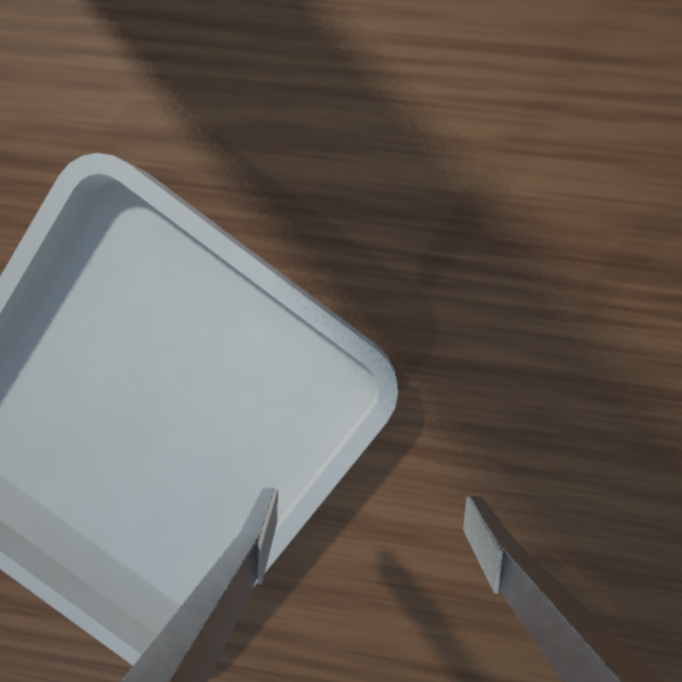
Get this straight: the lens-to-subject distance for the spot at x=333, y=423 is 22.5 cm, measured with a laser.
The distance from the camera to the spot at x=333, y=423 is 22.5 cm.
